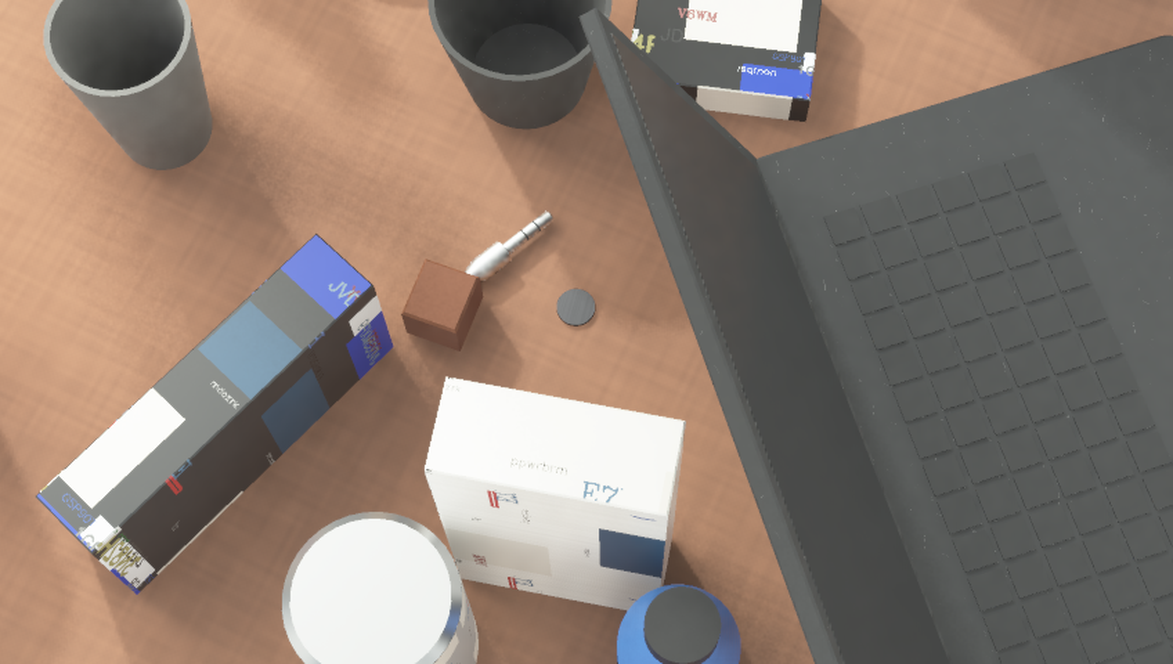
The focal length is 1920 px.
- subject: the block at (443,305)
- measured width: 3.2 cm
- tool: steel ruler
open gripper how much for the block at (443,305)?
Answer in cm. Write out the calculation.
Physical span ≈ 3.2 cm, as given
No estimate is needed, so the answer is 3.2 cm.
